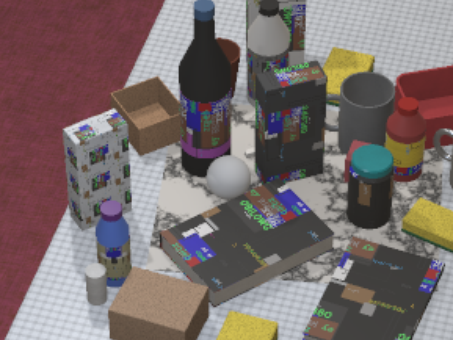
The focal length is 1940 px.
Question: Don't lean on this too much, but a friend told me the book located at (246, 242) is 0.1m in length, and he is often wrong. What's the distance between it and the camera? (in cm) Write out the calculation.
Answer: True size ≈ 21.3 cm
Endpoints: (183, 272), (310, 209)
Size in pixels = √((310 − 183)² + (272 − 209)²) = 142 px
Distance from the camera = focal length × true size ÷ size in pixels = 1940 × 21.3 ÷ 142 = 291.0 cm
